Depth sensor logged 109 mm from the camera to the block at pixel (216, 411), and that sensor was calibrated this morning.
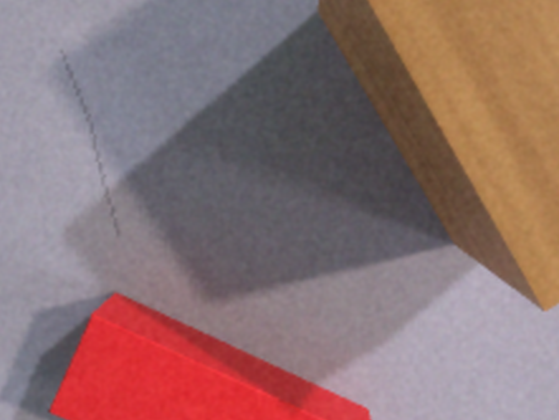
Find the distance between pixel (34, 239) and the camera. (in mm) ~122 mm
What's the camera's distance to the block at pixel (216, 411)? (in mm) 109 mm
